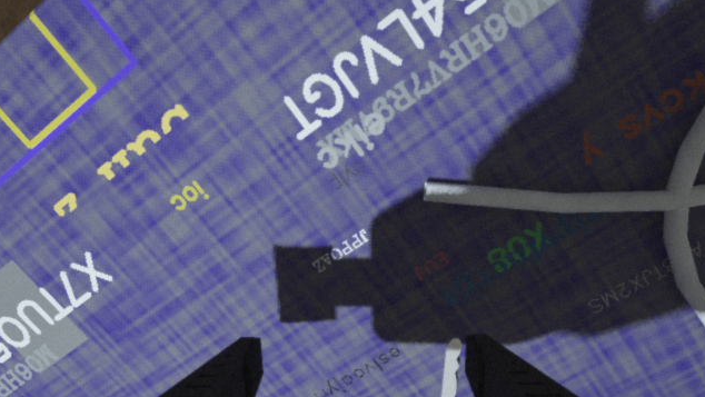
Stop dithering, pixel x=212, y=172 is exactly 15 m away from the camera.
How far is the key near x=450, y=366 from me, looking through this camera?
Around 16.5 centimeters.
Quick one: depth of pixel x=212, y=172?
Roughly 15.3 centimeters. The 15 m figure must have the wrong number or unit.
